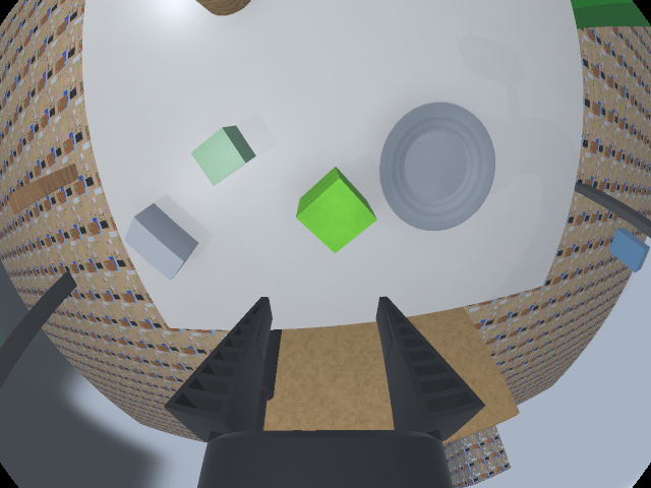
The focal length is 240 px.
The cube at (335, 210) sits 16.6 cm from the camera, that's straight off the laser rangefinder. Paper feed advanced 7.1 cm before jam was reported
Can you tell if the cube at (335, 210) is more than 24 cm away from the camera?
No

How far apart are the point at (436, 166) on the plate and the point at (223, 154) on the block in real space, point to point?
Approximately 17 cm

